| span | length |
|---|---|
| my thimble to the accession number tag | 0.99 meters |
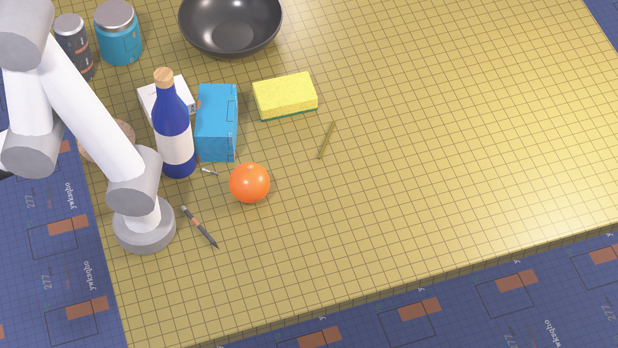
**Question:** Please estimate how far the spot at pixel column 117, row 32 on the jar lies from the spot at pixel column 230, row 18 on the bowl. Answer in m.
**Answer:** ~0.23 meters.

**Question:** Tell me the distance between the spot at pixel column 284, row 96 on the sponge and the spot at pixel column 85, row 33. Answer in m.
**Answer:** ~0.36 meters.

